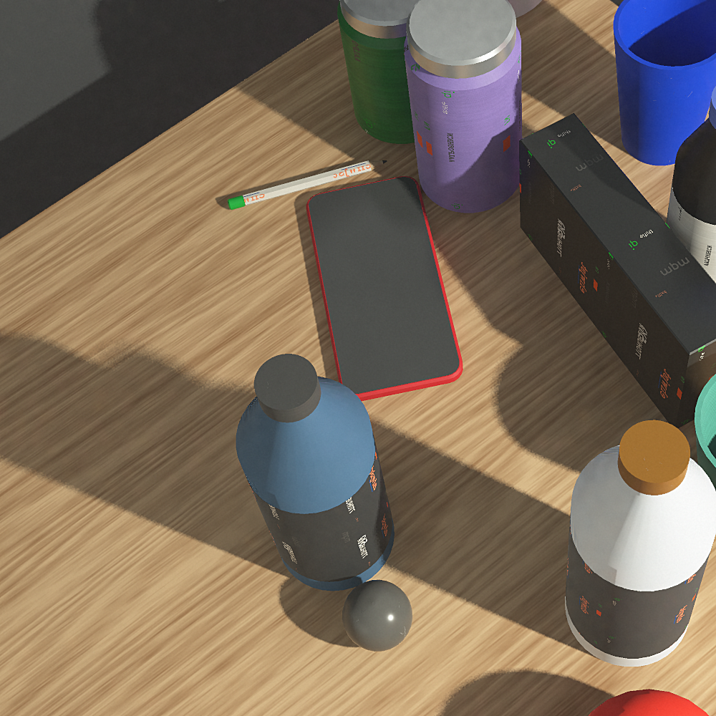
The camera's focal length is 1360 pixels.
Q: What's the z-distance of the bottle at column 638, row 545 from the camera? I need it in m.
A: 0.611m or so.
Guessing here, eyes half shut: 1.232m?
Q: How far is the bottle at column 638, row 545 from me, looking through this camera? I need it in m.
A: Estimated at 0.611m.
